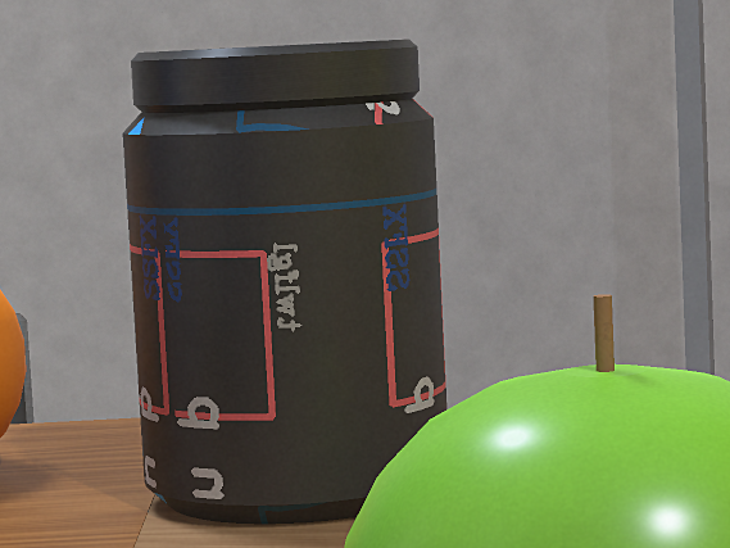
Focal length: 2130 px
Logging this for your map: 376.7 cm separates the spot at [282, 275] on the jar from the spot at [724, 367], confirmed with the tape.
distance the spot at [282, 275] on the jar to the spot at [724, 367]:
376.7 cm
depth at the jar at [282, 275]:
50.8 cm
